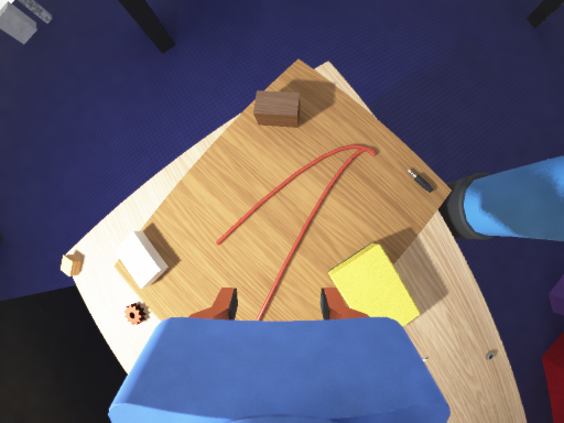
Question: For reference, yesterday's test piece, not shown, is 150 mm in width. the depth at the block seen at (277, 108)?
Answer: about 313 mm

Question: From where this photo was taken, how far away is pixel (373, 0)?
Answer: about 1282 mm

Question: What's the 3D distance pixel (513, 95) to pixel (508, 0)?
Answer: about 986 mm

